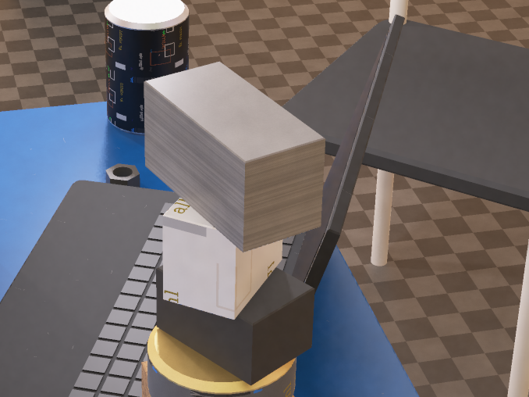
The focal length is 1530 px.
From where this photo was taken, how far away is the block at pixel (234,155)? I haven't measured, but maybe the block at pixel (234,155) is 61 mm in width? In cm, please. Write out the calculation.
Real span ≈ 7.0 cm
Opposite edges: (188, 203), (276, 103)
Span in pixels = √((276 − 188)² + (203 − 103)²) = 133 px
Distance = focal length × real span / span in pixels = 1530 × 7.0 / 133 = 80.5 cm
